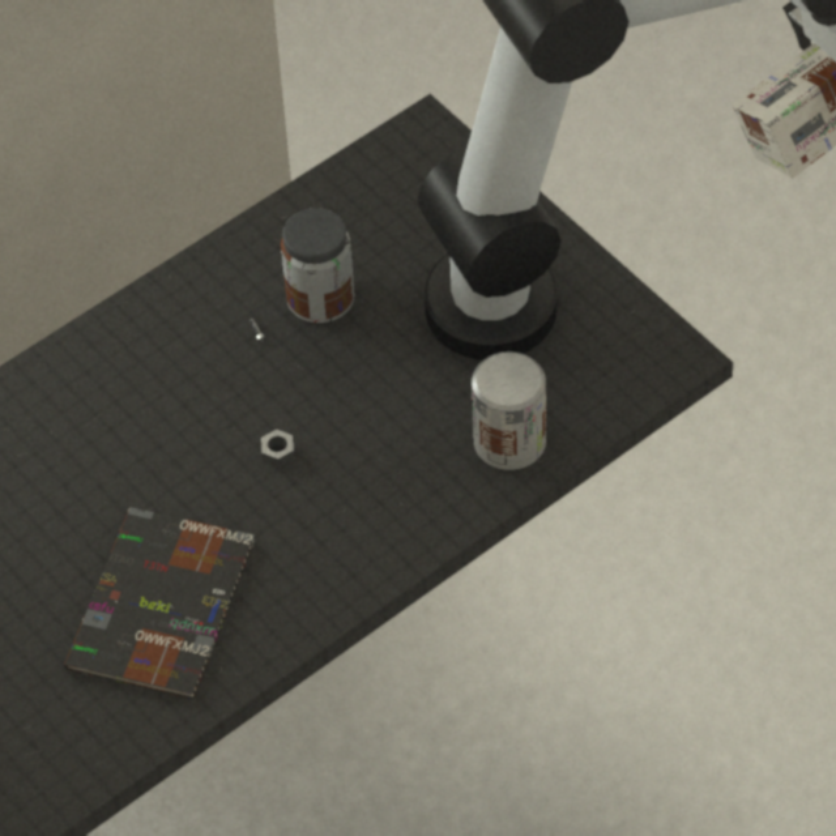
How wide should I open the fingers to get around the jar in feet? Approximately 0.2 ft.
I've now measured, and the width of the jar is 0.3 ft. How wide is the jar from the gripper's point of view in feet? 0.3 ft wide.
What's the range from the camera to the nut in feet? That's 14.3 ft.
